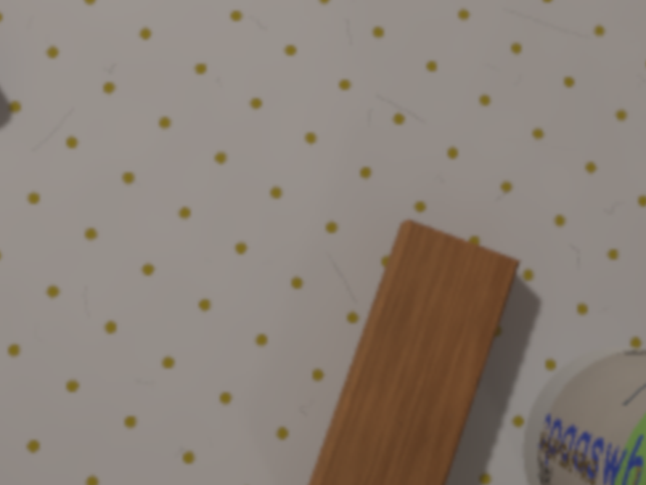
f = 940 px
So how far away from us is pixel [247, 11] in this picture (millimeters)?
274 mm.

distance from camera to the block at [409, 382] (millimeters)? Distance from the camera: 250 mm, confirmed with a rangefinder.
250 mm.

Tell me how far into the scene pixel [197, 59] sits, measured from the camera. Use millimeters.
266 mm.

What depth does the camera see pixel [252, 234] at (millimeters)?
265 mm.

